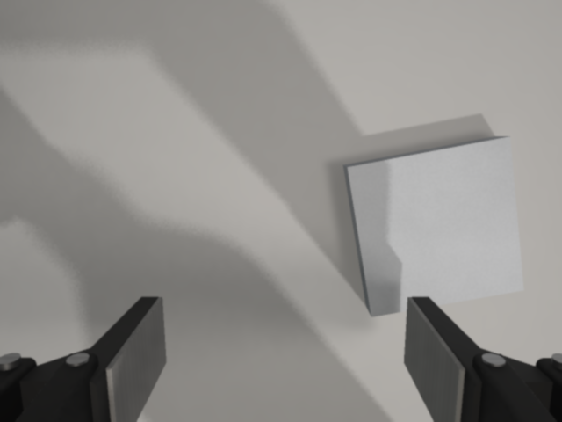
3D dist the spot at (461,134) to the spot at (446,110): 1 centimeter
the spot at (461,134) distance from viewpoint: 14.3 centimeters
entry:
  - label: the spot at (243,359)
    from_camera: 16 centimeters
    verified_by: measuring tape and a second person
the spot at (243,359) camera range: 16 centimeters
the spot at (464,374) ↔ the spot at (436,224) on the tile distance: 5.7 centimeters
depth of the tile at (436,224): 14.1 centimeters
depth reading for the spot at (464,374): 9.4 centimeters
